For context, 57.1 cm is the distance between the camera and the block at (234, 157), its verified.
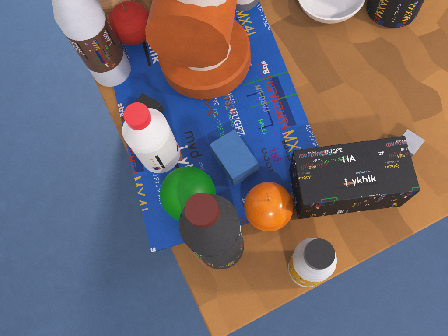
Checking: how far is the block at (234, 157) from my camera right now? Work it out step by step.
Distance = 57.1 cm (as stated)
There's nothing to calculate: the depth is 57.1 cm.
